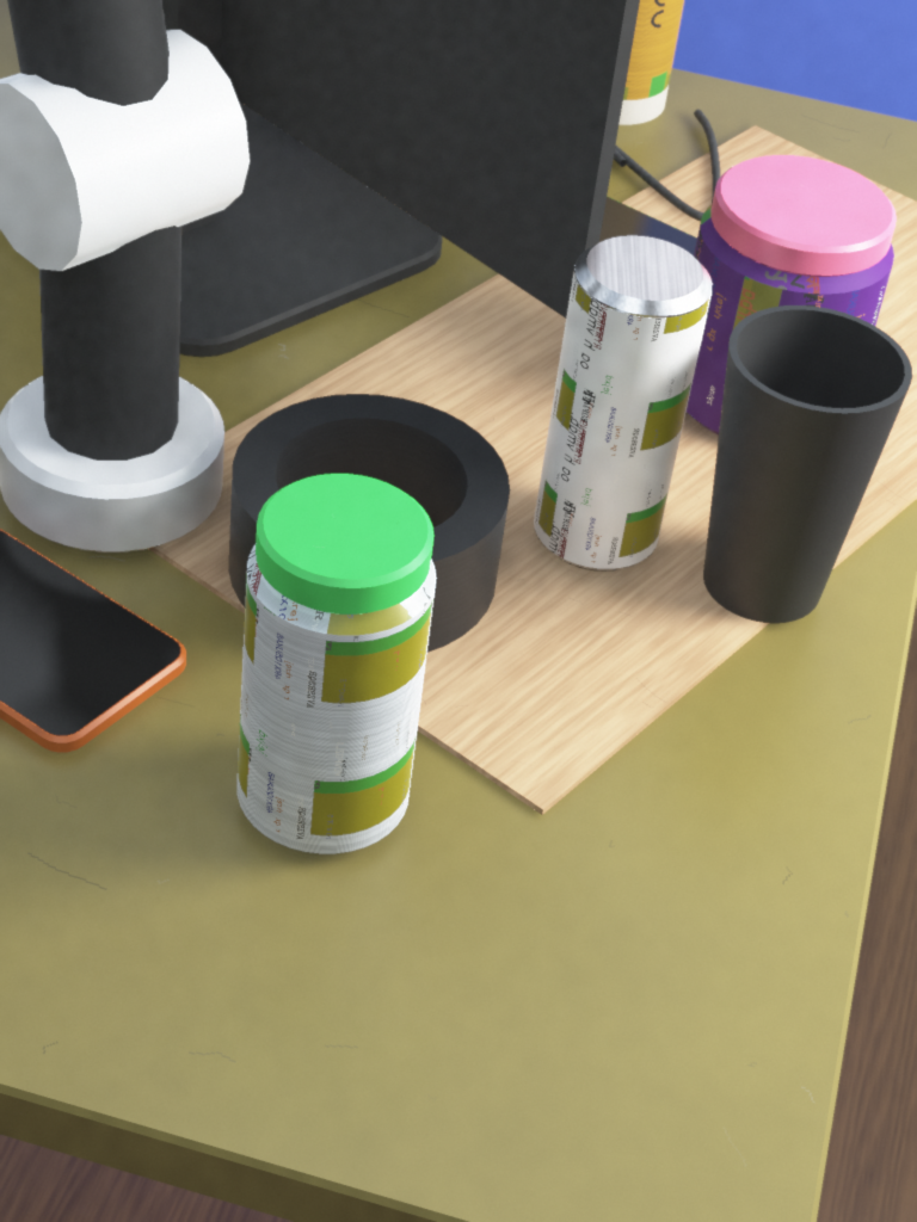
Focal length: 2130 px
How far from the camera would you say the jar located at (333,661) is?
about 686 mm
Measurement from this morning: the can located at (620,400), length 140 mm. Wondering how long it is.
140 mm
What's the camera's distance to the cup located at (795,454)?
about 811 mm
